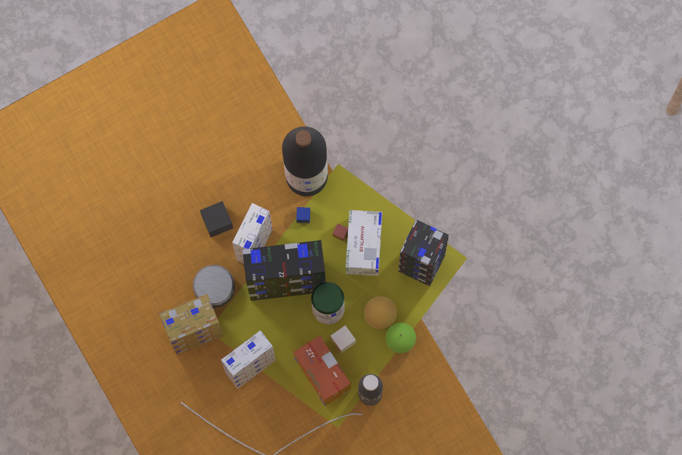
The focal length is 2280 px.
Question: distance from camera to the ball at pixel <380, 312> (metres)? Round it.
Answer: 4.6m

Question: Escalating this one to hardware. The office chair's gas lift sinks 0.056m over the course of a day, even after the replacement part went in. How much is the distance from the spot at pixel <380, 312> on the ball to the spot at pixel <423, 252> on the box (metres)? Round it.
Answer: 0.2m

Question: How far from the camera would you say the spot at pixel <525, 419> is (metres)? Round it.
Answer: 5.4m

